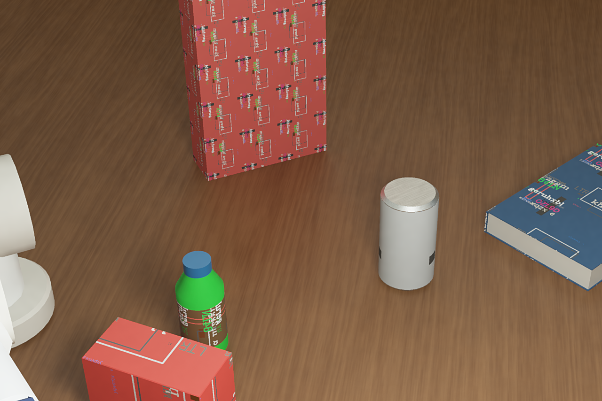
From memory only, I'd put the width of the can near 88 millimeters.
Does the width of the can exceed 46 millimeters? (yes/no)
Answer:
Yes
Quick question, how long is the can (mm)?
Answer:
133 millimeters
